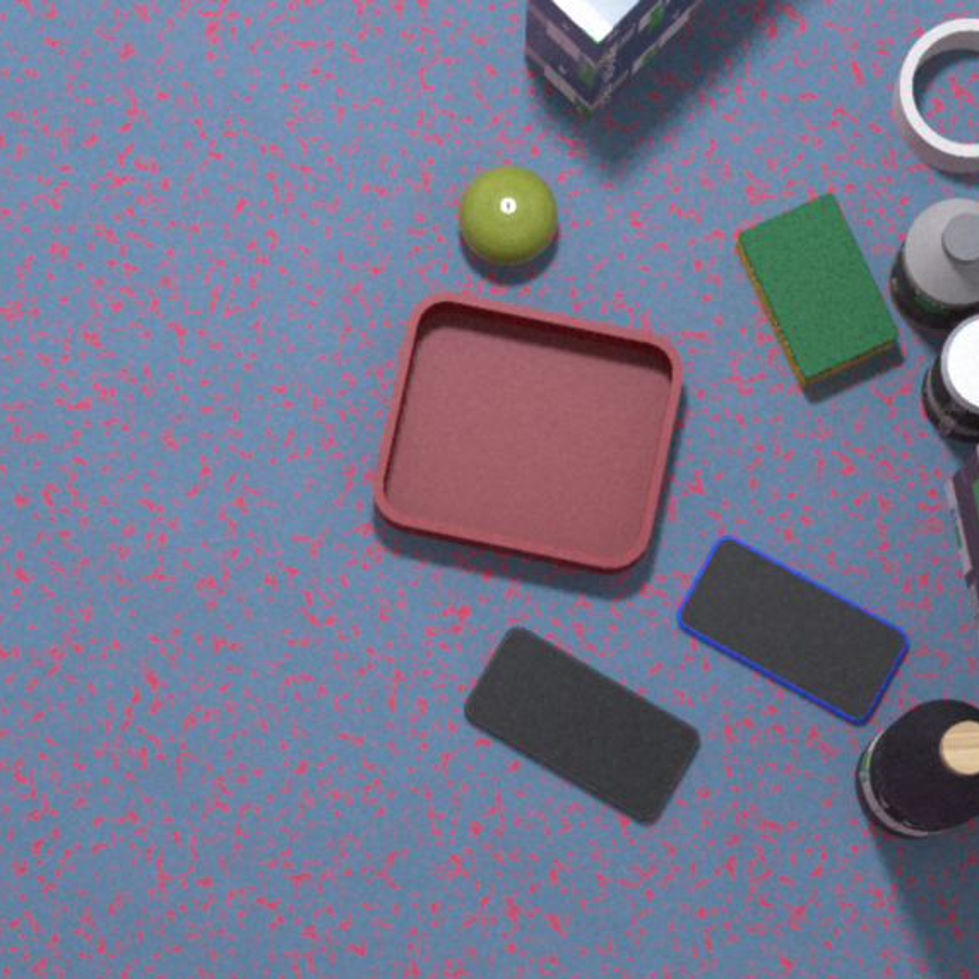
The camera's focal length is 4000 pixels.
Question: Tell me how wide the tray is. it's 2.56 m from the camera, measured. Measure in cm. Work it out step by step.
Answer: Distance ≈ 256.0 cm (your figure)
Edge pixels: (390, 404), (665, 461)
Apparent span = √((665 - 390)² + (461 - 404)²) = 281 px
Physical span = distance · apparent span / focal length = 256.0 · 281 / 4000 = 18.0 cm
